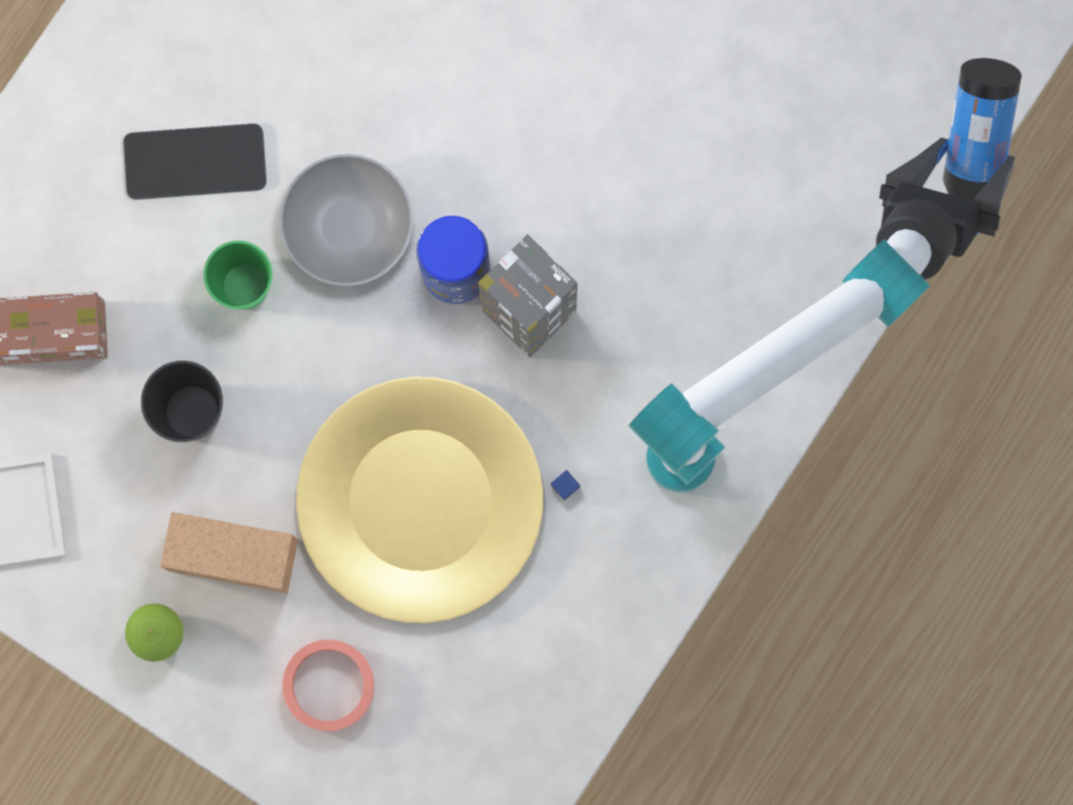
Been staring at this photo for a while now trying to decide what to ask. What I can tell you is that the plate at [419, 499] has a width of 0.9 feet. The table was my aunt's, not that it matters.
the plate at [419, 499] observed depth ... 12.3 feet
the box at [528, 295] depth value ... 11.7 feet
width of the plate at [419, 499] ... 0.9 feet
